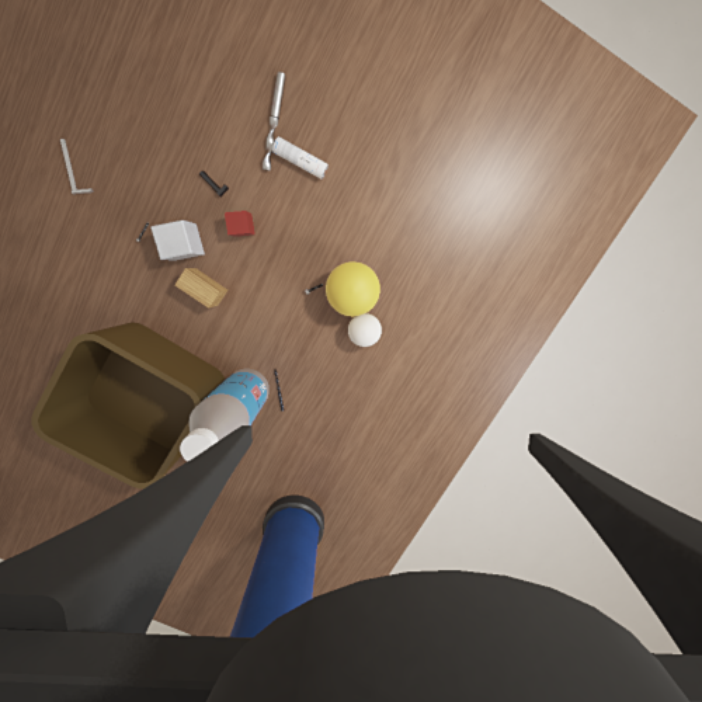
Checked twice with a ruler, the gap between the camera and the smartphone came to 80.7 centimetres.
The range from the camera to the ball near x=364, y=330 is 41.7 centimetres.
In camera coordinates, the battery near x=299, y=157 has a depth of 39.2 centimetres.
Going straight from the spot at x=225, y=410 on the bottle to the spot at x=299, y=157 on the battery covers 29.9 centimetres.
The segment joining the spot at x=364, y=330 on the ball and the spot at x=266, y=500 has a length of 30.4 centimetres.
